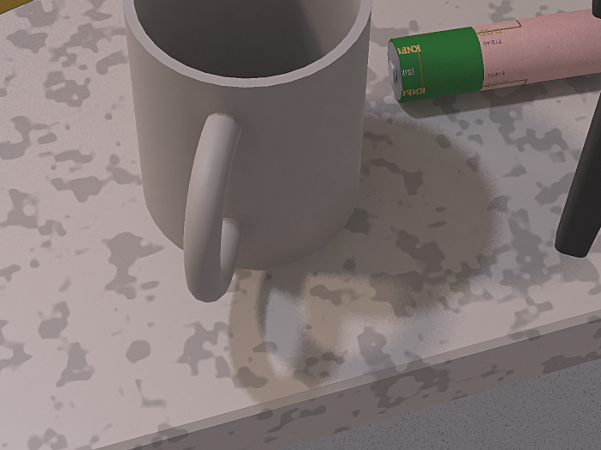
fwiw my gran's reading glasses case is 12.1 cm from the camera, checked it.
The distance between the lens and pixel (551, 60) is 53.2 cm.
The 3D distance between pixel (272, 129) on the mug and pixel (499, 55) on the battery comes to 11.1 cm.
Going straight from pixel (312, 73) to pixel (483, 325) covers 10.3 cm.
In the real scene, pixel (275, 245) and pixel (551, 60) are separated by 11.3 cm, point to point.
